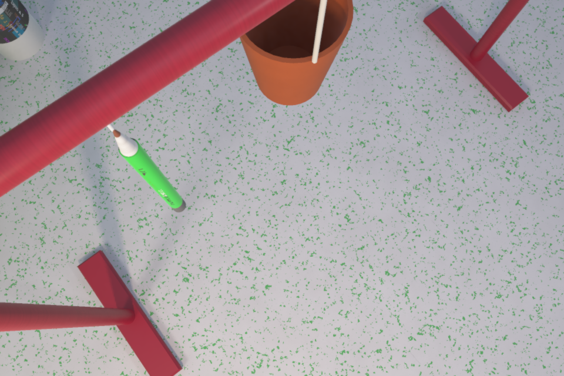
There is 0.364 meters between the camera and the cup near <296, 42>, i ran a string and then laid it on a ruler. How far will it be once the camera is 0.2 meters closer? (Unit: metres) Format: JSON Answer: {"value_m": 0.164}
